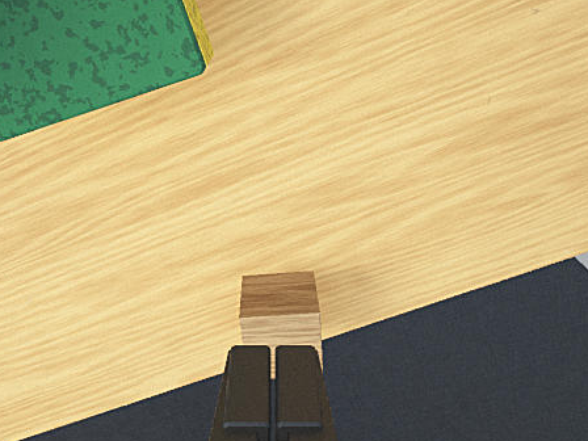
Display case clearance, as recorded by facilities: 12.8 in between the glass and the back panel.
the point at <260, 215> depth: 10.3 in
